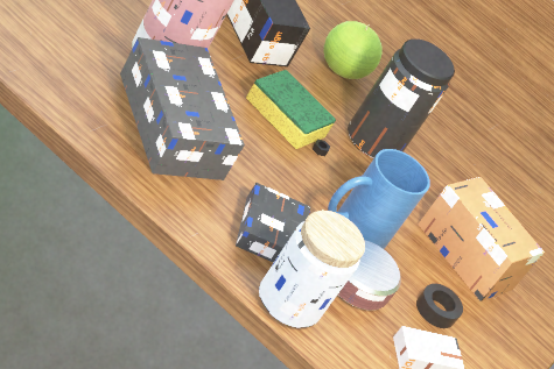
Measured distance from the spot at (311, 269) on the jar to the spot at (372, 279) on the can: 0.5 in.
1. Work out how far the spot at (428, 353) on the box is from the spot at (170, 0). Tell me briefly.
Approximately 1.7 ft.
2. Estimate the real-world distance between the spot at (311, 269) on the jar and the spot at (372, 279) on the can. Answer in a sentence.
0.5 in can't be right. It looks like about 0.5 ft.
